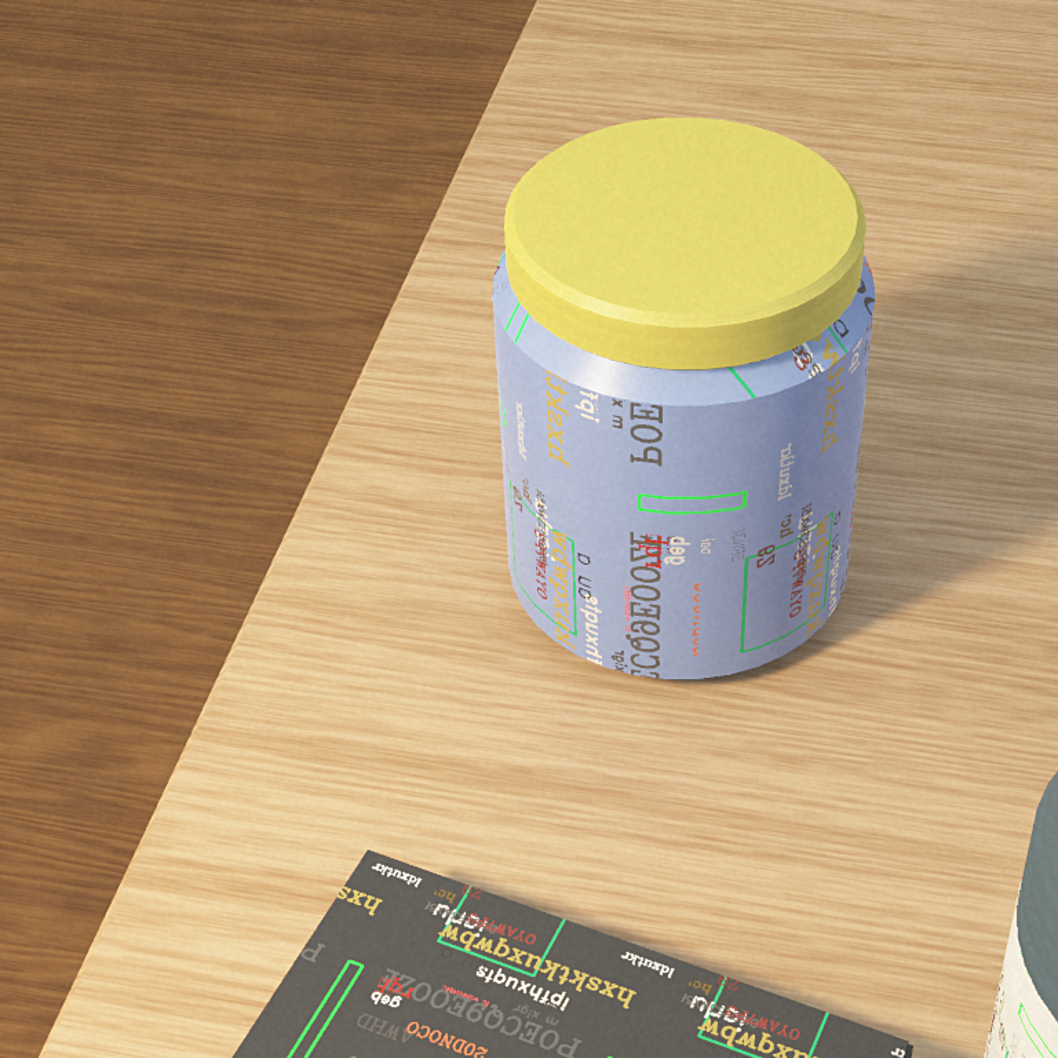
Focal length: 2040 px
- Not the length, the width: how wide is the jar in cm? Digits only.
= 8.2
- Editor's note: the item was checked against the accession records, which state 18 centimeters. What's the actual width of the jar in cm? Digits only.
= 18
